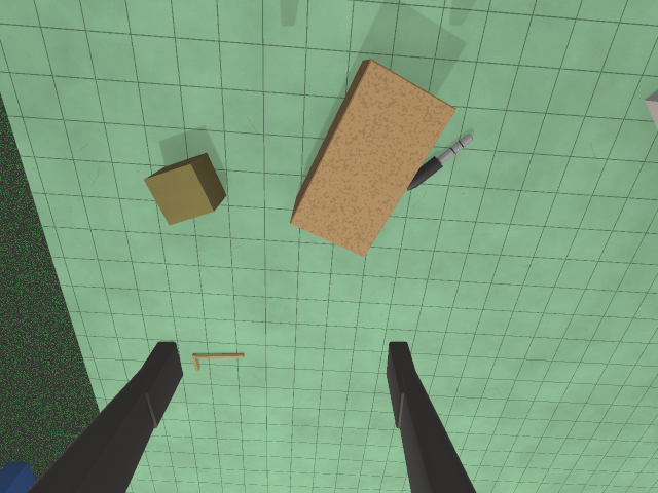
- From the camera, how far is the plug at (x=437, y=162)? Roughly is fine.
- 0.28 m
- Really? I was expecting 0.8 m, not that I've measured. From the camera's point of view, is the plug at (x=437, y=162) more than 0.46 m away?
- no
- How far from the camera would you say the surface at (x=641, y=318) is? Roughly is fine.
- 0.37 m
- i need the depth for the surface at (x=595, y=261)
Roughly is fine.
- 0.34 m
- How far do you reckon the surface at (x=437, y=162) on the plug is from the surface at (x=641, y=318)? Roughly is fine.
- 0.28 m
